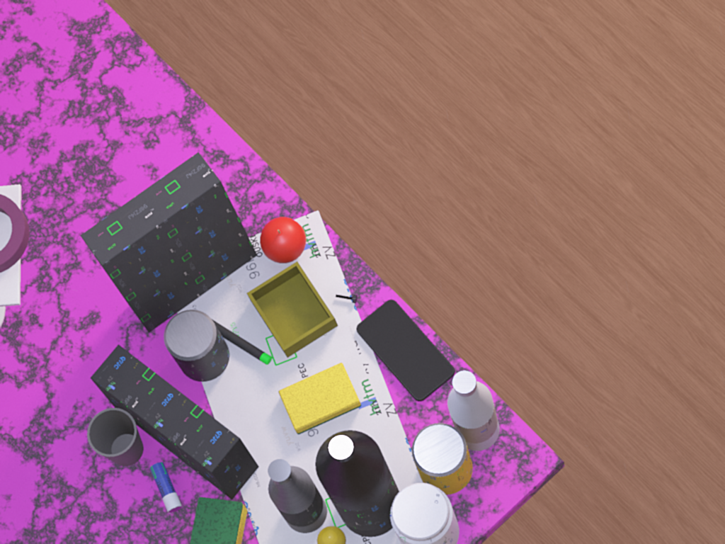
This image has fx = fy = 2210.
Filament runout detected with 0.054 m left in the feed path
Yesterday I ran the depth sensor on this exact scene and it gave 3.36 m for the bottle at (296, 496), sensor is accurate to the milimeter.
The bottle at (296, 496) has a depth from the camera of 3.36 m.
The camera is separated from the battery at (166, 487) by 3.56 m.
